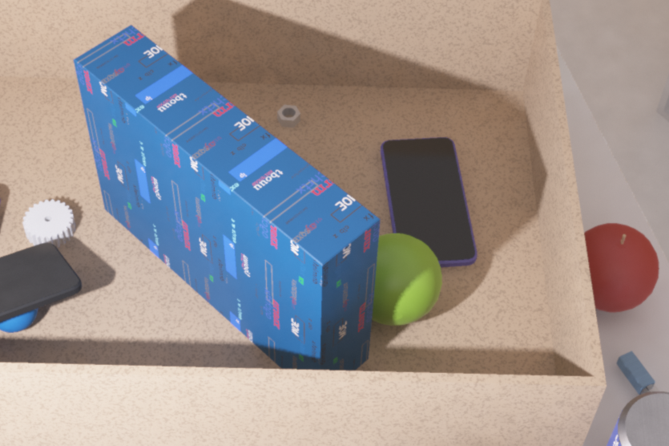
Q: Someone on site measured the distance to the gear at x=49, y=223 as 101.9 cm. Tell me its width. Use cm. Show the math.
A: Distance ~ 101.9 cm (from the question)
Opposite edges: (24, 220), (74, 225)
Apparent span = sqrt((74 - 24)**2 + (225 - 220)**2) = 50 px
Focal length ~ 1170 px
Actual span = distance * apparent span / focal length = 101.9 * 50 / 1170 = 4.4 cm
